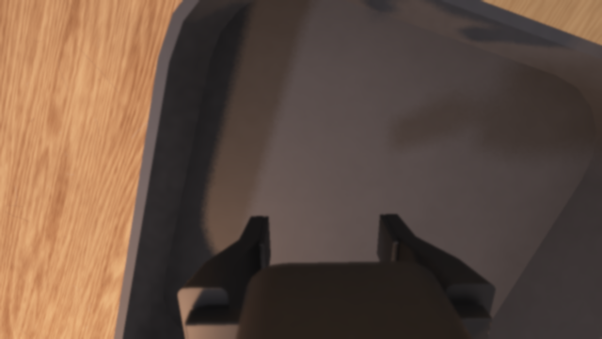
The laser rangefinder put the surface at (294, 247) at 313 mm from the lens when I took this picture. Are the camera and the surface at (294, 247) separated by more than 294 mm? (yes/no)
Yes.
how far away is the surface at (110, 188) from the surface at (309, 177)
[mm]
182 mm.
